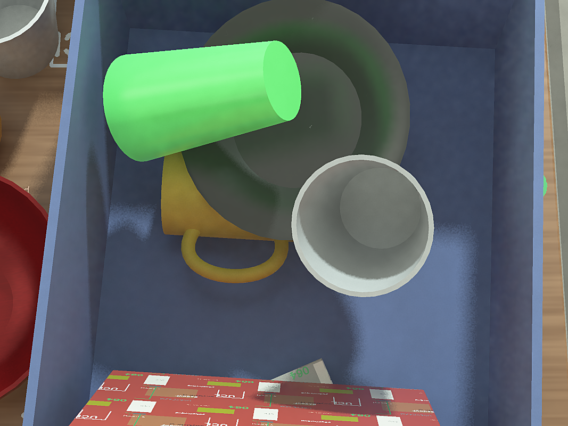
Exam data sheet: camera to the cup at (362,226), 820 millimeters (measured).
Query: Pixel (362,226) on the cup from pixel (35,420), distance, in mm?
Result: 255 millimeters
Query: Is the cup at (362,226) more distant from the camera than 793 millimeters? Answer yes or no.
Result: yes
